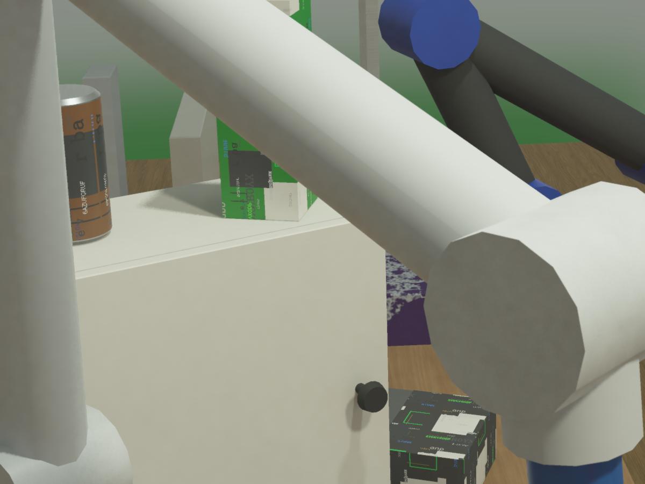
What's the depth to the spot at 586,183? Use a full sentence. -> The distance between the lens and the spot at 586,183 is 538.1 cm.
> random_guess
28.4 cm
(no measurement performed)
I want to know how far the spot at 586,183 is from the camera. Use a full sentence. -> The spot at 586,183 sits 538.1 cm from the camera.
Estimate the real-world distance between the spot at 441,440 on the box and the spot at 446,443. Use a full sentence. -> In the real scene, the spot at 441,440 on the box and the spot at 446,443 are separated by 0.8 cm, point to point.
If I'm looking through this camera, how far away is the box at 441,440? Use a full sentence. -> The distance between the lens and the box at 441,440 is 132.3 cm.
